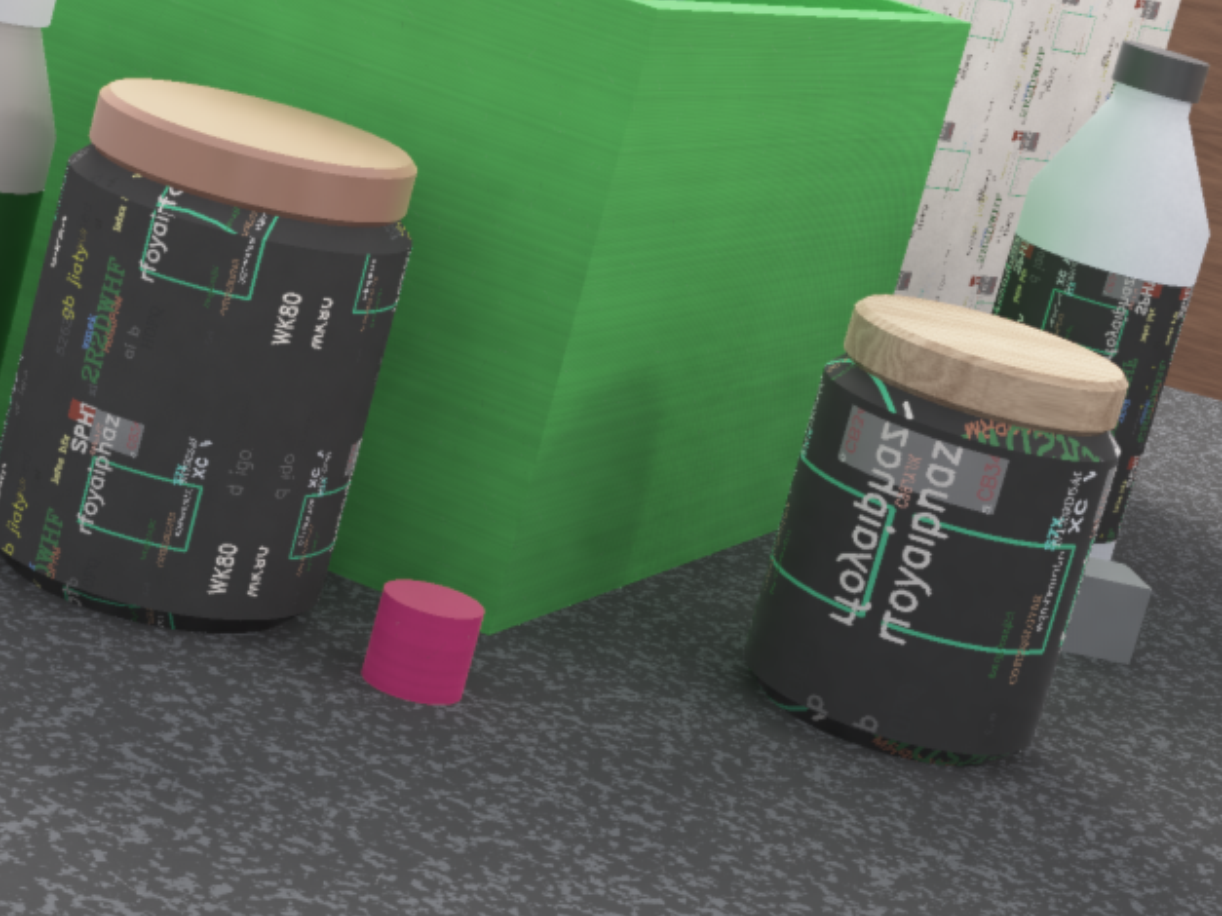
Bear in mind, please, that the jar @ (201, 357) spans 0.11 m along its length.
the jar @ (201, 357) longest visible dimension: 0.11 m
